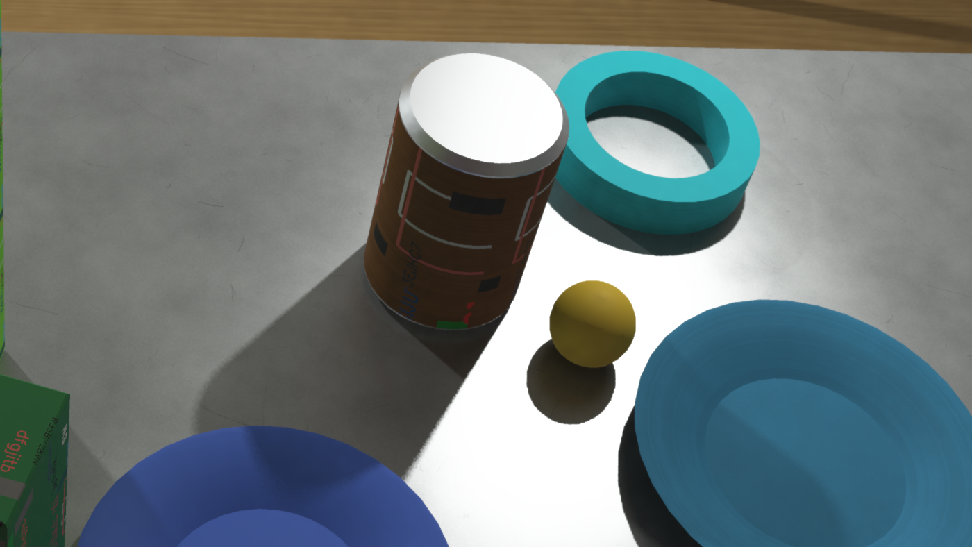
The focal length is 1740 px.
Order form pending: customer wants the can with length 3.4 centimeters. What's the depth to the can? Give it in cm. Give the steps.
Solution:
True span ~ 12.6 cm
Edges: (436, 328), (497, 57)
Span in the image = sqrt((497 - 436)**2 + (328 - 57)**2) = 278 px
Depth = focal length * true span / span in the image = 1740 * 12.6 / 278 = 78.9 cm
